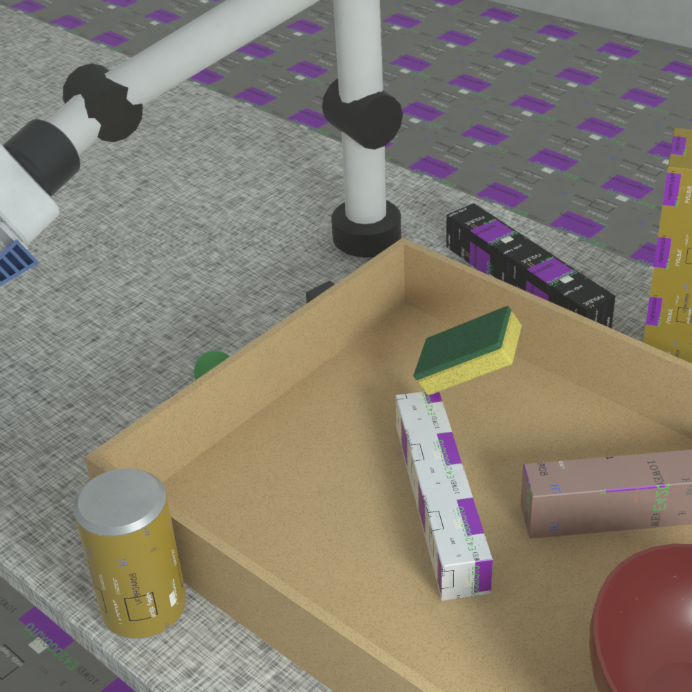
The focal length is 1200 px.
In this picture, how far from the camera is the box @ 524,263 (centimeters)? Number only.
119.2
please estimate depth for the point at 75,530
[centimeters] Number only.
99.4
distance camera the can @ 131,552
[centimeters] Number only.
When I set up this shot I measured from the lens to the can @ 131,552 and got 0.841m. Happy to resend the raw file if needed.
84.1
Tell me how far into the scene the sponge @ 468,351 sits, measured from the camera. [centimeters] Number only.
100.8
